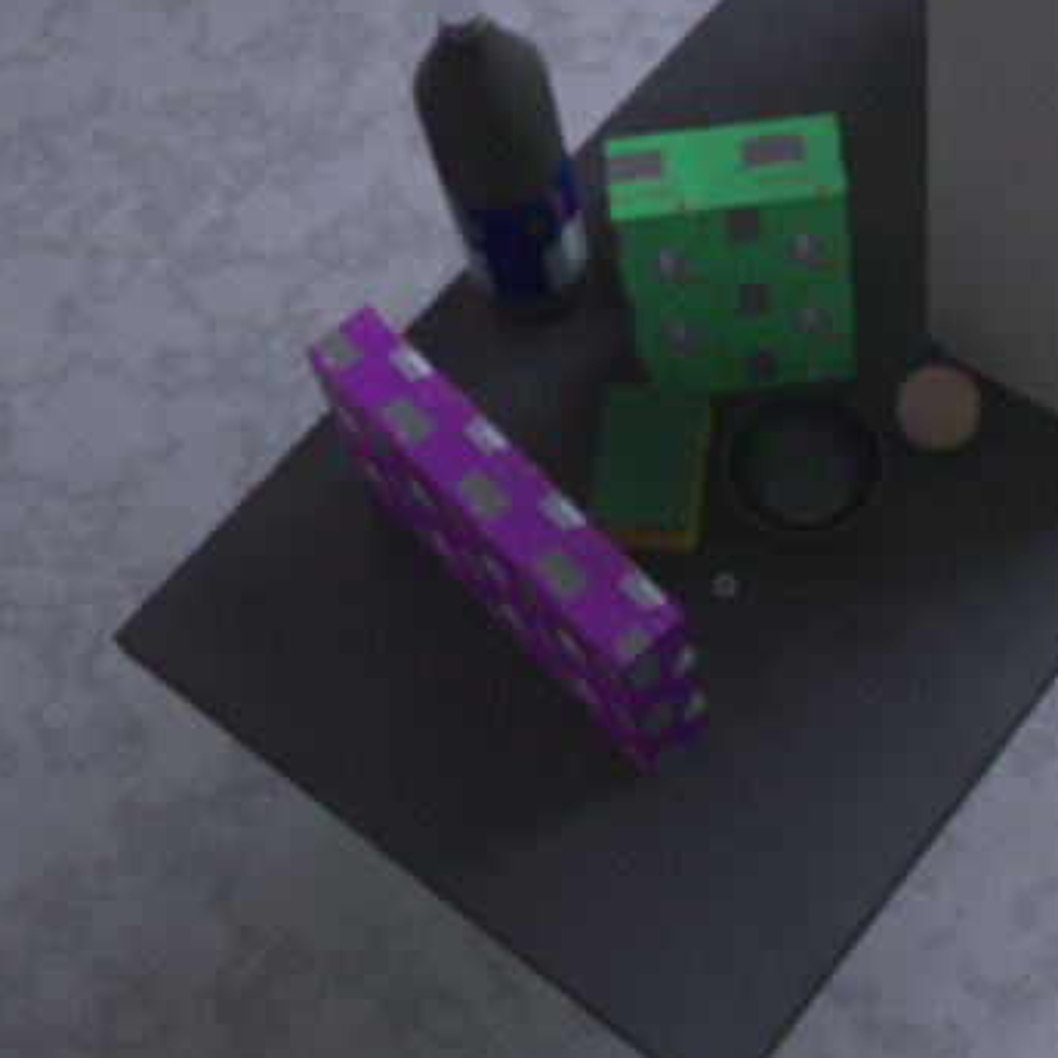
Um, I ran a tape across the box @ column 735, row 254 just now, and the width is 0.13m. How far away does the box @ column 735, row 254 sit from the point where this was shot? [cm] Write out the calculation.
Real span: about 13.0 cm (your figure)
Edges: (623, 271), (847, 244)
Apparent span = sqrt((847 - 623)^2 + (271 - 244)^2) = 226 px
Focal length: about 2350 px
Depth = focal length * real span / apparent span = 2350 * 13.0 / 226 = 135.2 cm
